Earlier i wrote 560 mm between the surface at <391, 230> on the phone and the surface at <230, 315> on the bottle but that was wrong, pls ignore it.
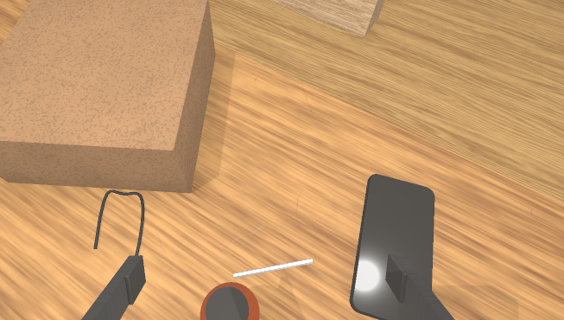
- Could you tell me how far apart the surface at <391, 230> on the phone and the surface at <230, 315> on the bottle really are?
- around 213 mm
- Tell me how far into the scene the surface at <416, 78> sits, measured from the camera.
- around 1762 mm
